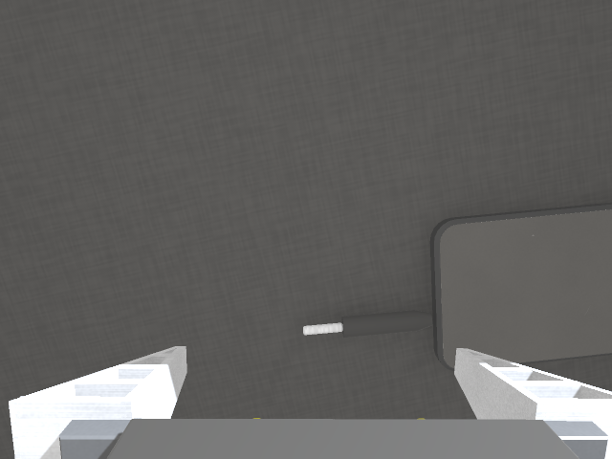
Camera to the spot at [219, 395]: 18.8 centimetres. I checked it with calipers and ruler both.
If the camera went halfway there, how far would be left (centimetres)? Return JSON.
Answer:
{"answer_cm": 9.4}
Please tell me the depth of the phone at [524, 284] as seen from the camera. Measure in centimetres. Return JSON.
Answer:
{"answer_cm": 17.8}
